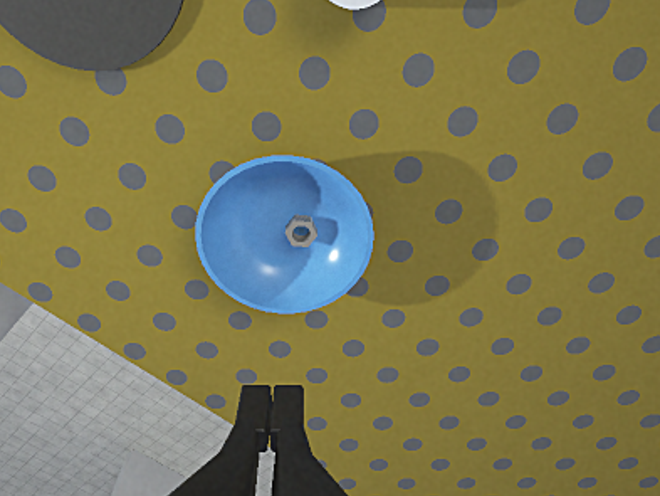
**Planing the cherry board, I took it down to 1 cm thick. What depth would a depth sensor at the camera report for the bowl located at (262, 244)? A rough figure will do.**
27 cm

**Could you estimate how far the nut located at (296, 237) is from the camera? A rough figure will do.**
26 cm

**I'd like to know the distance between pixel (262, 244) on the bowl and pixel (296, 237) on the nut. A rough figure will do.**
2 cm

